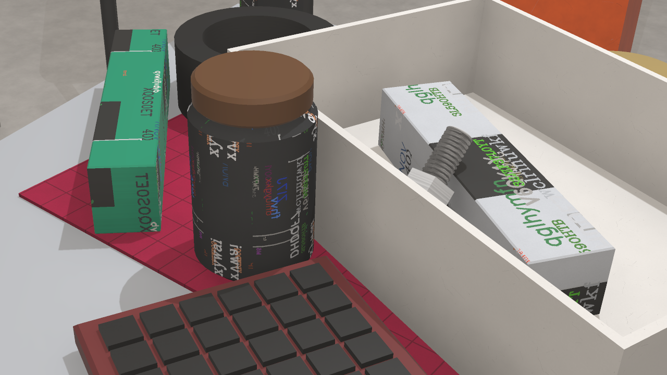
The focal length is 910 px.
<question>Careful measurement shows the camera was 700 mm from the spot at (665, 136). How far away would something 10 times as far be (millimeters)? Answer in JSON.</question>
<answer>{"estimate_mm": 7000}</answer>
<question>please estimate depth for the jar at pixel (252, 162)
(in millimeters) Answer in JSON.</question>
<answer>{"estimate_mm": 562}</answer>
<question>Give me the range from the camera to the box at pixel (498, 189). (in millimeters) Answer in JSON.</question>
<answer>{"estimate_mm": 625}</answer>
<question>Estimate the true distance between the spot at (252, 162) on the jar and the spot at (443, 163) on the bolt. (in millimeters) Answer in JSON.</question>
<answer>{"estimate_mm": 143}</answer>
